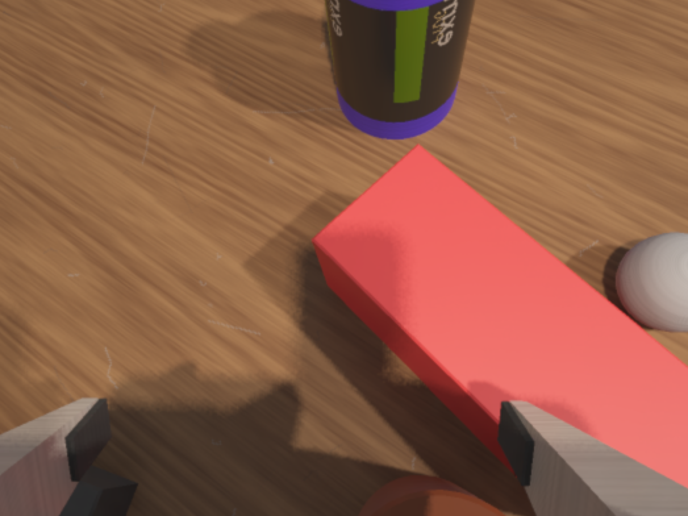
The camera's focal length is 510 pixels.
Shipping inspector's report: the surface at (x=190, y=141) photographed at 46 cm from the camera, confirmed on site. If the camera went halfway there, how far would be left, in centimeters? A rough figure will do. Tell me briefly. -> That would be 23 cm.
